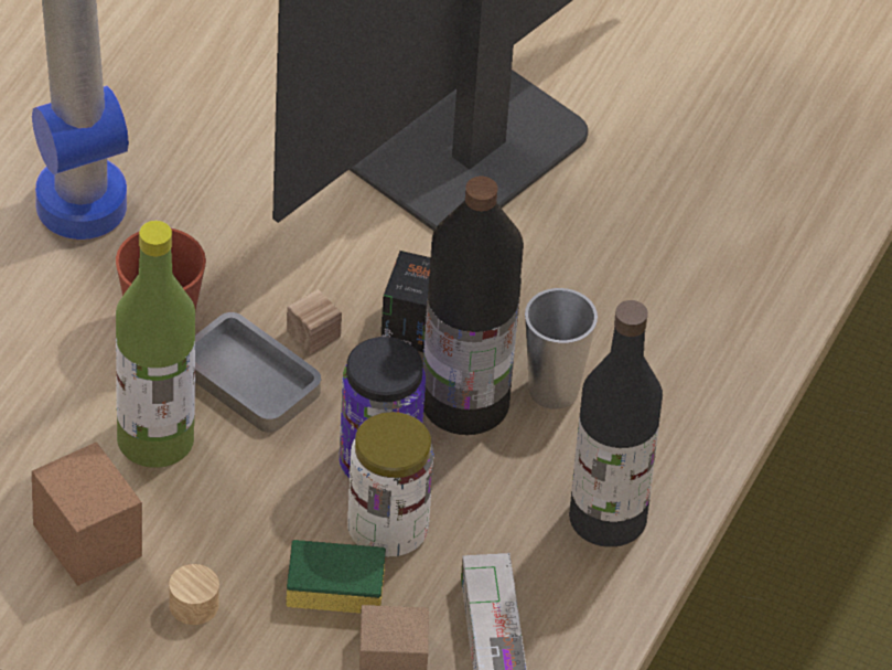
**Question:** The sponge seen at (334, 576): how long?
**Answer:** Probably 0.09 metres.

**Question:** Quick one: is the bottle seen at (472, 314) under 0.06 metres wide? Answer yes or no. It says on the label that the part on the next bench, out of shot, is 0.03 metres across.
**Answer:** No.

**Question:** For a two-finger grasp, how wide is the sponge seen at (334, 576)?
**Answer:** 0.07 metres

